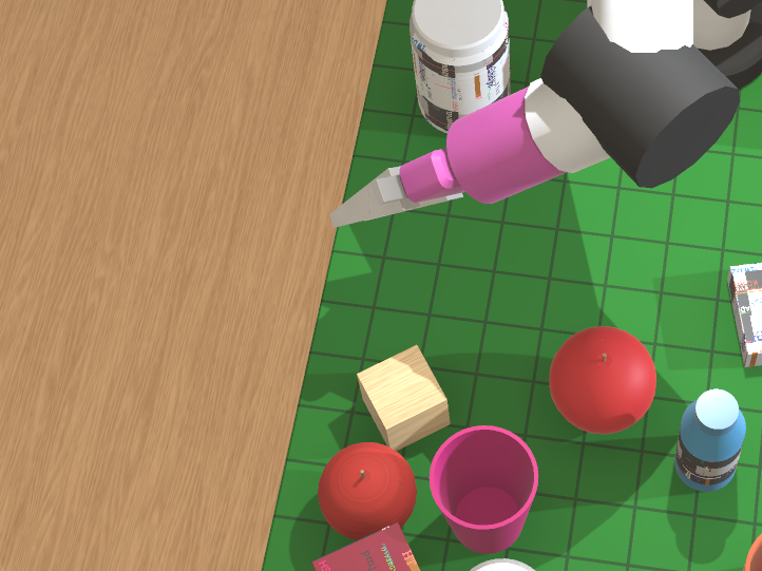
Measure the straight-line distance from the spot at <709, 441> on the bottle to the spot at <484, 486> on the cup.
about 0.18 metres
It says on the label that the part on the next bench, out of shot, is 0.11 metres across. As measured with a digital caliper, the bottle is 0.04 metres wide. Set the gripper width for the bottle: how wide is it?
0.04 metres
